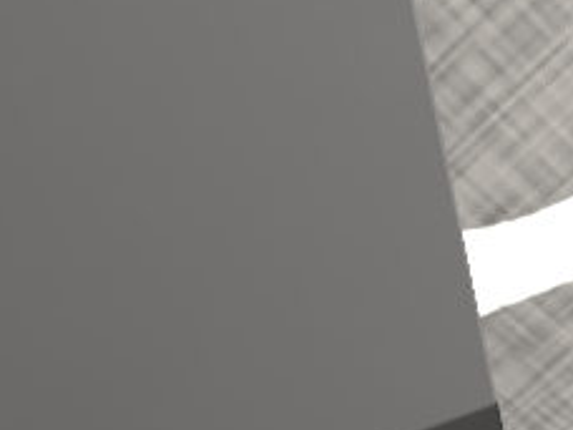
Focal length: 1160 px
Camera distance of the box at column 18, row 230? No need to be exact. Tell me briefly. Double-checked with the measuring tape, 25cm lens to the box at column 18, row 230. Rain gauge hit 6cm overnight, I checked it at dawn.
25cm from the camera.

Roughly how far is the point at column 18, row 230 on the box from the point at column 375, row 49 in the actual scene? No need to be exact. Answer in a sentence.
It comes to 9cm.

